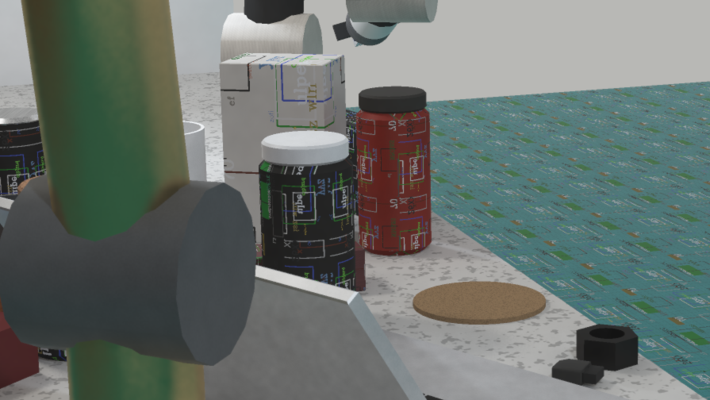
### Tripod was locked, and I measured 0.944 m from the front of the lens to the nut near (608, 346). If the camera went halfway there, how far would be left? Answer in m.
0.472 m

